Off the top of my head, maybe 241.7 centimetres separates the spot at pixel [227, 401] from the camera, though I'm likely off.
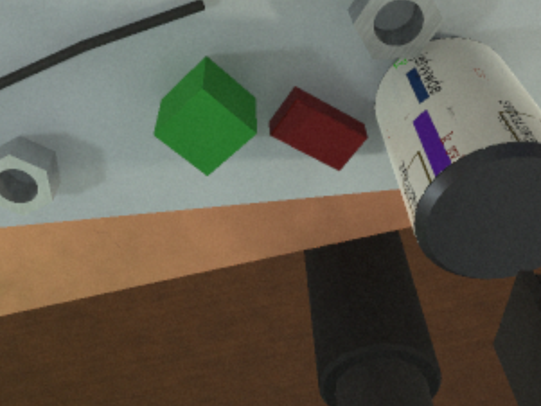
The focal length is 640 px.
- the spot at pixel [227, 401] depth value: 205.1 centimetres
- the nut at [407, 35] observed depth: 32.5 centimetres
